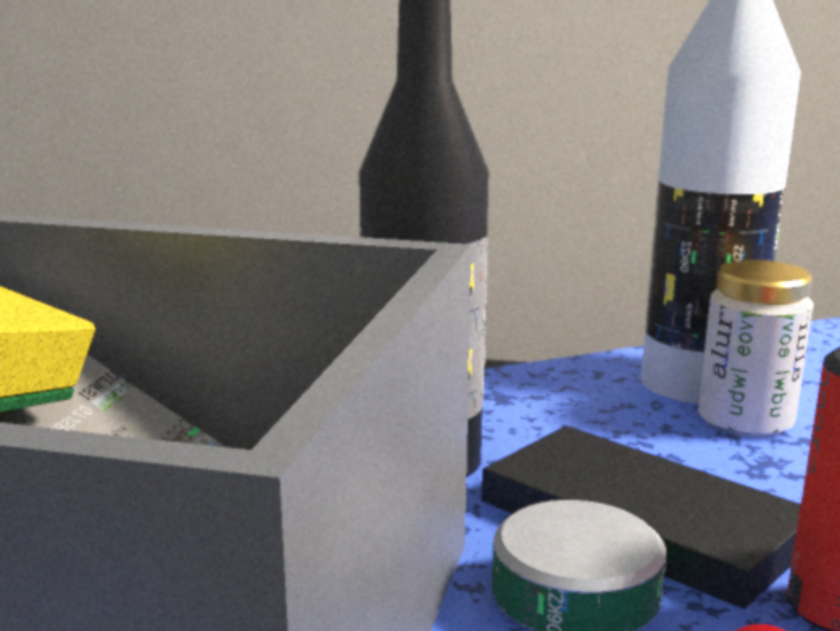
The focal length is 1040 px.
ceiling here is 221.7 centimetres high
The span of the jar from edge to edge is 6.3 centimetres.
